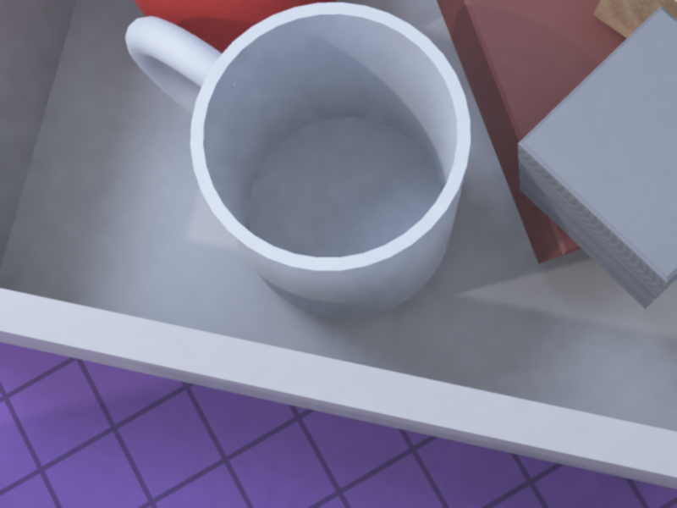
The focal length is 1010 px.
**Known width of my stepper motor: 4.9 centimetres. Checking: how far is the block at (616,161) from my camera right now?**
22.5 centimetres.

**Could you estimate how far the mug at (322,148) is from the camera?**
31.2 centimetres.

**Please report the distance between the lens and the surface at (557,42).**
27.2 centimetres.

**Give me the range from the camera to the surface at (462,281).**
30.5 centimetres.

